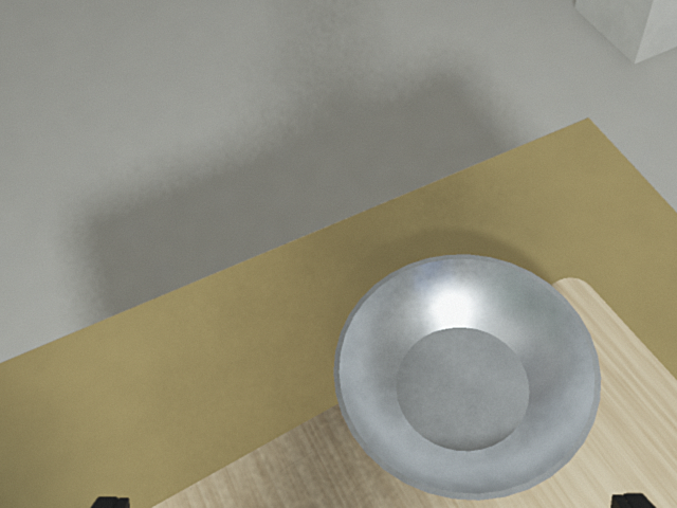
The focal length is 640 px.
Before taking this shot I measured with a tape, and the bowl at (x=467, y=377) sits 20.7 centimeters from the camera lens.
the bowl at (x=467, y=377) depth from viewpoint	20.7 centimeters.
